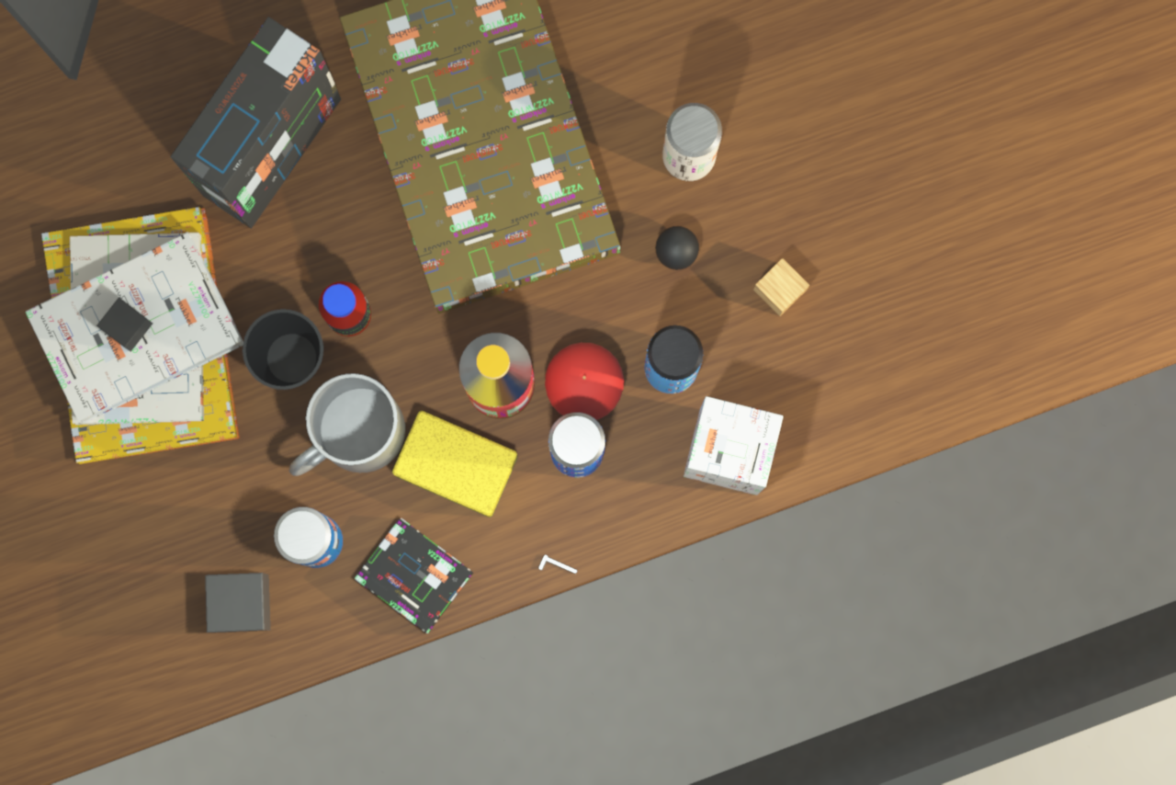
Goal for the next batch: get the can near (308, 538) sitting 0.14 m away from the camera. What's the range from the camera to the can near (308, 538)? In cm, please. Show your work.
True size ≈ 5.2 cm
Edges: (296, 562), (320, 513)
Size in the image = √((320 - 296)² + (562 - 513)²) = 55 px
Focal length ≈ 2660 px
Distance = focal length · true size / size in the image = 2660 · 5.2 / 55 = 251.5 cm
